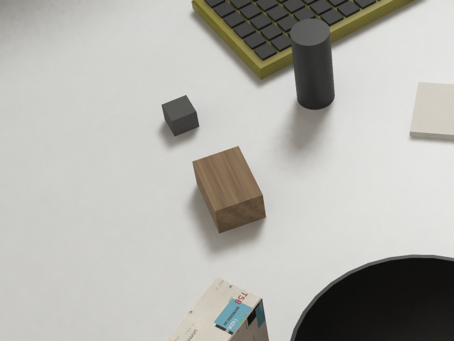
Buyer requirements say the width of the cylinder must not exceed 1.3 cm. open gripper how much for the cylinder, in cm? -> Roughly 3.4 cm.
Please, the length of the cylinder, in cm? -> Roughly 8.7 cm.
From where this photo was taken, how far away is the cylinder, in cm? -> Roughly 113.2 cm.
